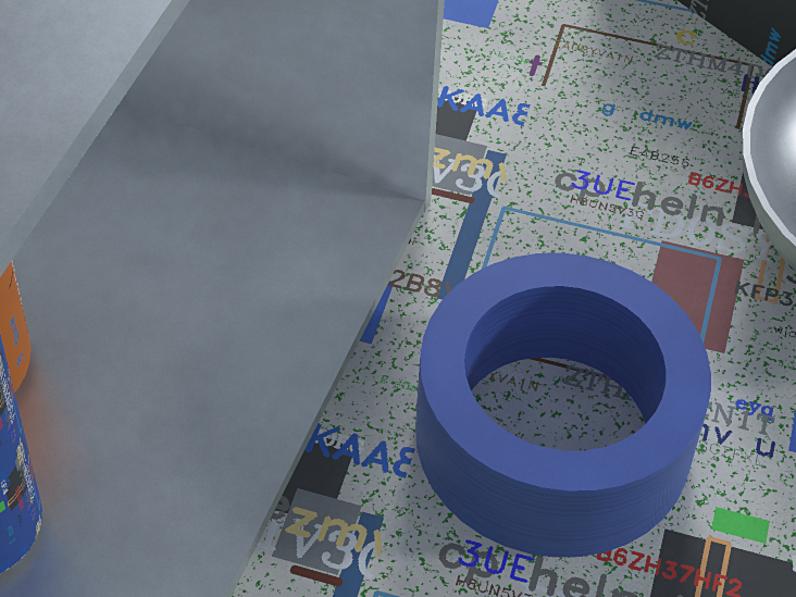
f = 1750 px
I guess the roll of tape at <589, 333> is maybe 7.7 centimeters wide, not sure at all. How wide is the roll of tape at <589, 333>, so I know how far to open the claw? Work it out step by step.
Distance from the camera ≈ 65.1 cm
Edge pixels: (419, 366), (697, 442)
Size in the image = √((697 - 419)² + (442 - 366)²) = 288 px
Actual size = distance from the camera × size in the image / focal length = 65.1 × 288 / 1750 = 10.7 cm
